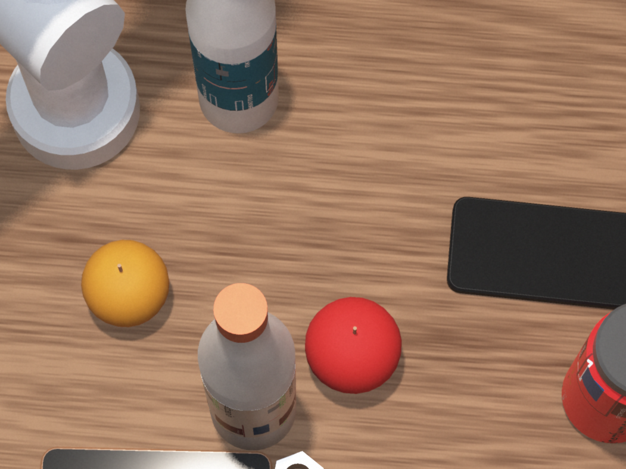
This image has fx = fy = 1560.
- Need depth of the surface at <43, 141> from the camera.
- 44.1 in from the camera.
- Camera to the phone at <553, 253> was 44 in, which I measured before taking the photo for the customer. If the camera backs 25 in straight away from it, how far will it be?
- That comes to 69 in.
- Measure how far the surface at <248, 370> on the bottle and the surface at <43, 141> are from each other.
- I get 11.4 in.
